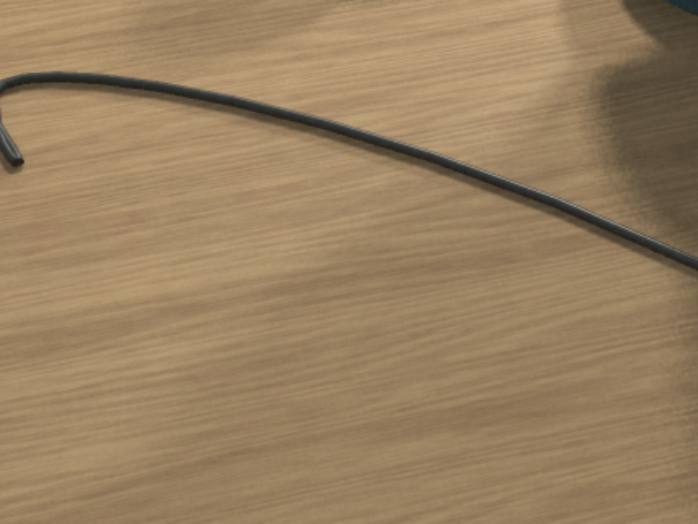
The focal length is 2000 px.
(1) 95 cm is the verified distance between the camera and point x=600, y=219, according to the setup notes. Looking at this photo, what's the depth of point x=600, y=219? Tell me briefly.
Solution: Depth: 95 cm.
